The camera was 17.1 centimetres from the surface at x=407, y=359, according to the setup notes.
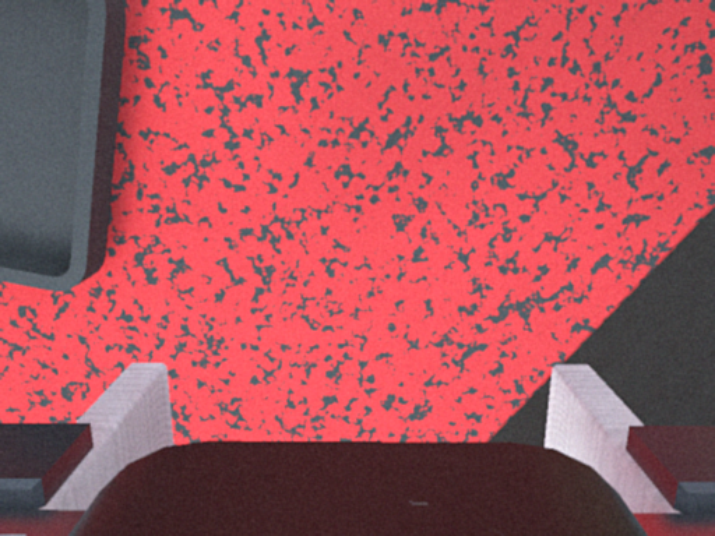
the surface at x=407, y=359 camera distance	17.1 centimetres
